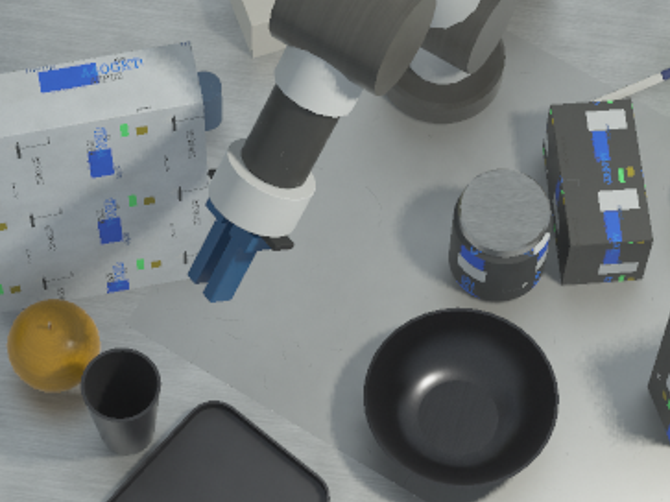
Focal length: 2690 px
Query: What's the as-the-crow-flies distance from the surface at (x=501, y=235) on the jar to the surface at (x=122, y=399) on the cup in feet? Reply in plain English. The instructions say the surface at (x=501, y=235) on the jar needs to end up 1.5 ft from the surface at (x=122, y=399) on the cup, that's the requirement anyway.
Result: The straight-line distance between the surface at (x=501, y=235) on the jar and the surface at (x=122, y=399) on the cup is 1.1 ft.
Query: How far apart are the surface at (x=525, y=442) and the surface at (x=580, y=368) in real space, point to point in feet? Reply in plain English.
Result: As the crow flies, the surface at (x=525, y=442) to the surface at (x=580, y=368) is 0.3 ft.
